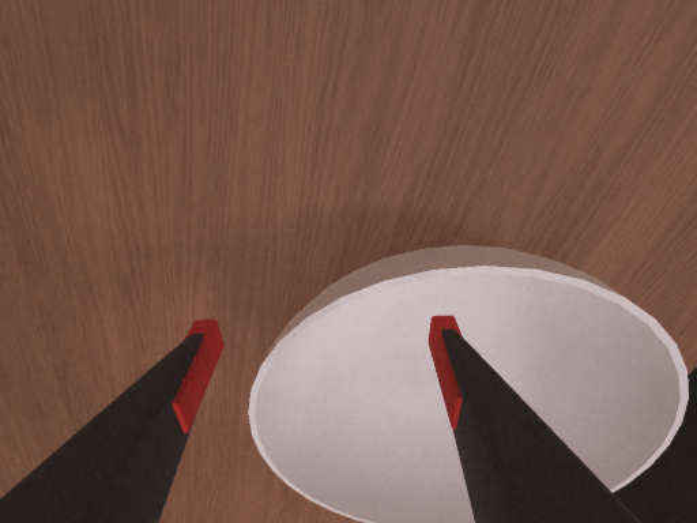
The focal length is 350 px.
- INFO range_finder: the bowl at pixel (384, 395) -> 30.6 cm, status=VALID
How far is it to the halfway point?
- Going by the figure you gave, it's 15.3 cm.
